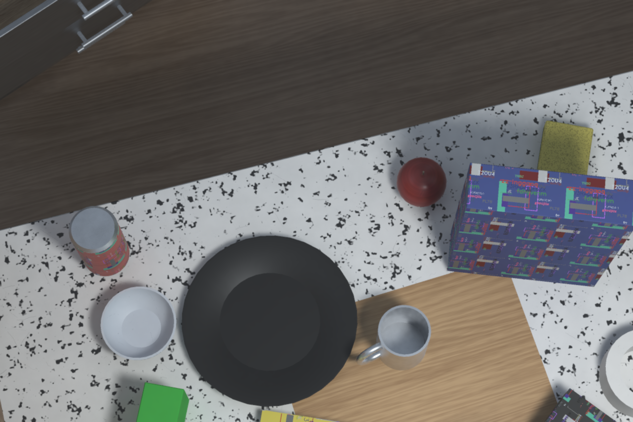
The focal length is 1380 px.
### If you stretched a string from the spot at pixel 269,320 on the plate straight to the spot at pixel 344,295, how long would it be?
Roughly 0.11 m.

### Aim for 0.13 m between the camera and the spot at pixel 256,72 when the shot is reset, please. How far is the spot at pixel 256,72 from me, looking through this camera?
Roughly 2.92 m.

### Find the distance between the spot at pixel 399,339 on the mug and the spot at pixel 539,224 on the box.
Roughly 0.3 m.

